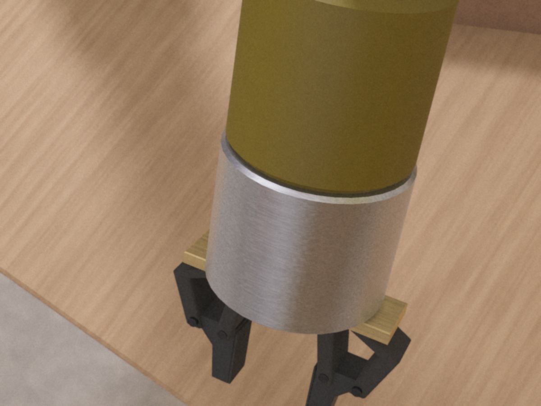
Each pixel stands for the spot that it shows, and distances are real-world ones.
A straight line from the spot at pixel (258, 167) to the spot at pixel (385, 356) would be 100 millimeters long.
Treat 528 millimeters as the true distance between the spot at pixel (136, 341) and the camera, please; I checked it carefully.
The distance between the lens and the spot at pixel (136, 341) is 528 millimeters.
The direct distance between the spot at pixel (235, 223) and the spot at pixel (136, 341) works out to 231 millimeters.
